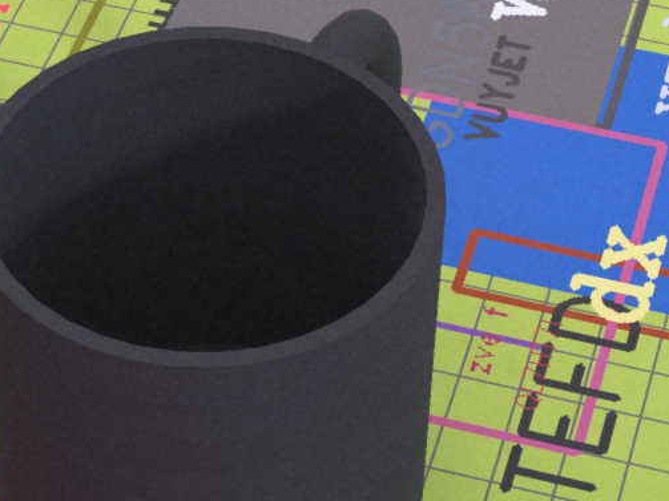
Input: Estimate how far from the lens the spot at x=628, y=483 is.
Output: 47.6 cm
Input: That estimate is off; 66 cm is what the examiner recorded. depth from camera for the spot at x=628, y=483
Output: 66 cm
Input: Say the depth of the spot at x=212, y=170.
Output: 63.5 cm
